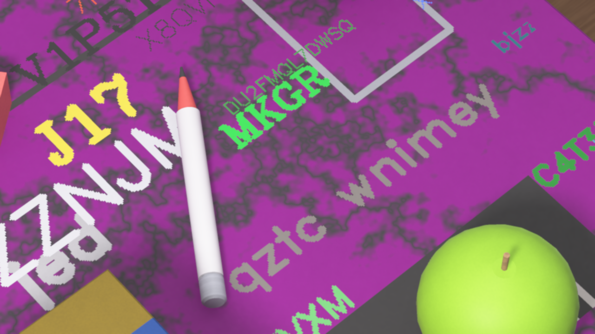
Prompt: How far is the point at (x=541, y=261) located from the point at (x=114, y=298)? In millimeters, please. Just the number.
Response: 169

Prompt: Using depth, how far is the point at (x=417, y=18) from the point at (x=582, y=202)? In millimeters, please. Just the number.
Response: 118

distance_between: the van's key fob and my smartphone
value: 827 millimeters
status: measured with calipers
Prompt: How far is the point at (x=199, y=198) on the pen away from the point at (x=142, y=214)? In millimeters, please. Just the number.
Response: 27

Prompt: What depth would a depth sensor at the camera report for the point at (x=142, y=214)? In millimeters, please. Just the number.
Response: 948

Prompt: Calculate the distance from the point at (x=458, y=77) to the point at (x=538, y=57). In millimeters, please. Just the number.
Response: 38

